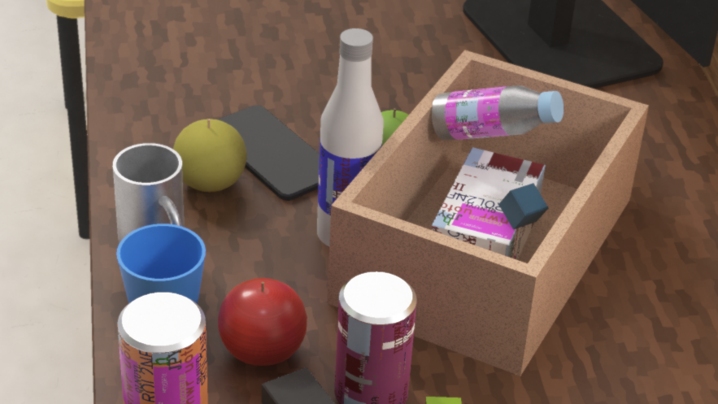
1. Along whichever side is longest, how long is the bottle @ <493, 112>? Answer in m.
Approx. 0.13 m.
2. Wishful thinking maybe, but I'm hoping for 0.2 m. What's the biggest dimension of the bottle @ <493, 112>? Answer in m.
Approx. 0.13 m.
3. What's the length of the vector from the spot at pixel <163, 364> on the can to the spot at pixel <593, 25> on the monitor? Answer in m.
Approx. 0.83 m.
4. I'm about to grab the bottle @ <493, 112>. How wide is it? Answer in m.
Approx. 0.05 m.
